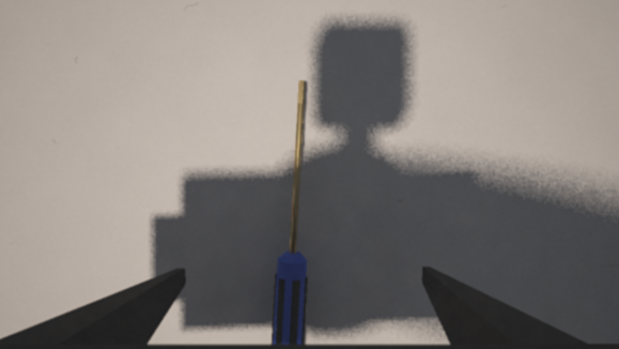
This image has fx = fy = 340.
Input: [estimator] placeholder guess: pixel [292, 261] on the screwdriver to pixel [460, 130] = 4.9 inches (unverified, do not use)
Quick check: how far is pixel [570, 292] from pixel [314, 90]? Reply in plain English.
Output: Looks like 6 inches.
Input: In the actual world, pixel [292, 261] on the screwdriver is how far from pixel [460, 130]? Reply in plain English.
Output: Roughly 3.8 inches in a straight line.
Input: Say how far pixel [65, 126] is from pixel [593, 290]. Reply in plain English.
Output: I get 10 inches.
